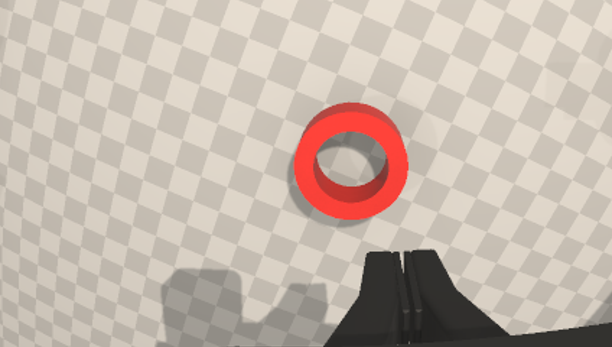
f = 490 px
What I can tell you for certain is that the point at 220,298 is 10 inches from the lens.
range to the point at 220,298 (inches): 10
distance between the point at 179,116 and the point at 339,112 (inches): 3
